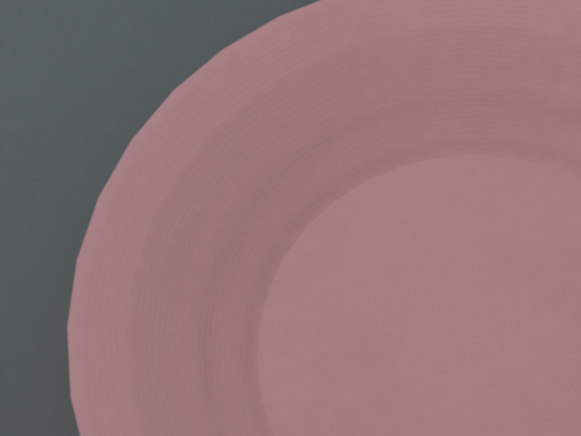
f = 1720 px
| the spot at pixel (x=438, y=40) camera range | 36 cm. |
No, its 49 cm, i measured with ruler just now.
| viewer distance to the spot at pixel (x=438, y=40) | 49 cm. |
